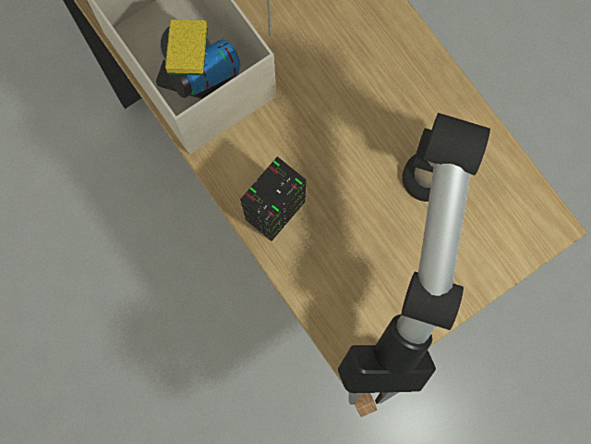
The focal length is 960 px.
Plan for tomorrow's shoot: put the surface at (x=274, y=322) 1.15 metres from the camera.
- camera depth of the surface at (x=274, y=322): 2.67 metres
